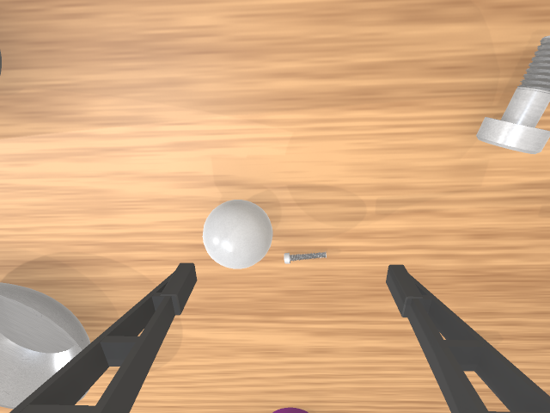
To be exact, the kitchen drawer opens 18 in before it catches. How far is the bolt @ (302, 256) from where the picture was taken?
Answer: 7.9 in
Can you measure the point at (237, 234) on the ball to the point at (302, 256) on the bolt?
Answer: 2.5 in
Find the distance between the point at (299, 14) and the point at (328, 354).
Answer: 10.1 in
